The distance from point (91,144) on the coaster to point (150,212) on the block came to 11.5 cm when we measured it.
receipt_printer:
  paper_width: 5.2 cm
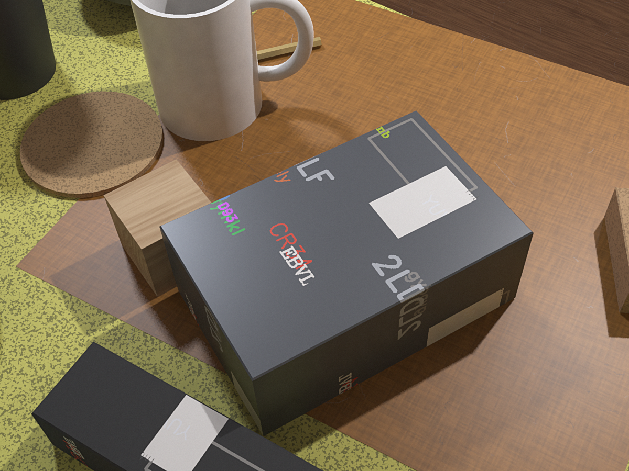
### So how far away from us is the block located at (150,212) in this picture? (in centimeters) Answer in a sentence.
The camera is separated from the block located at (150,212) by 44.3 cm.

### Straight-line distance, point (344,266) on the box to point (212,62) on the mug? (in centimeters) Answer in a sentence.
Measured in 3D, the distance from point (344,266) on the box to point (212,62) on the mug is 16.4 cm.

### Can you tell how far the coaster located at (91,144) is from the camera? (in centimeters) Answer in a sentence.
The distance between the lens and the coaster located at (91,144) is 53.3 cm.

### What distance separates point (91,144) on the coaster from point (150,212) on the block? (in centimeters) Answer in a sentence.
The direct distance between point (91,144) on the coaster and point (150,212) on the block works out to 11.5 cm.

